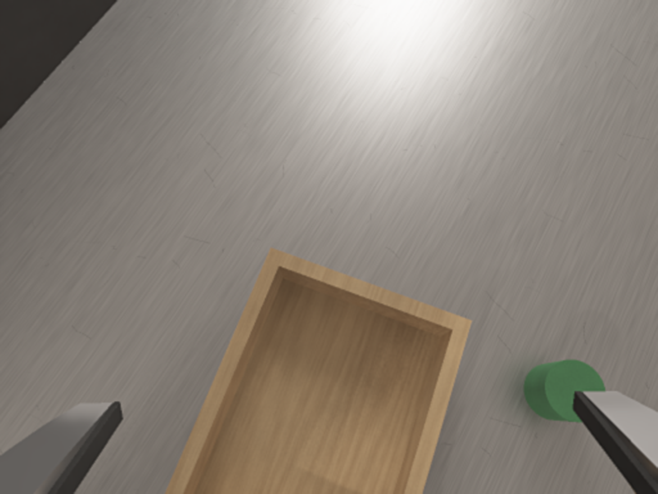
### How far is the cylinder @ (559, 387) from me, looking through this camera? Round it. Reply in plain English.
Looks like 9in.

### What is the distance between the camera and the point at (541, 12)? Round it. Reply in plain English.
The camera is 13in from the point at (541, 12).

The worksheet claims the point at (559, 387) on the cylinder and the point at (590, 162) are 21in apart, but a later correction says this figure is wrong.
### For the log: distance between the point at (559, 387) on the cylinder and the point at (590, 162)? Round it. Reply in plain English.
Close to 6in.

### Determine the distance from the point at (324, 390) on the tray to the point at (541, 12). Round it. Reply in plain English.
11in

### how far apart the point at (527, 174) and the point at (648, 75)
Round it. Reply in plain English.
Around 4in, point to point.

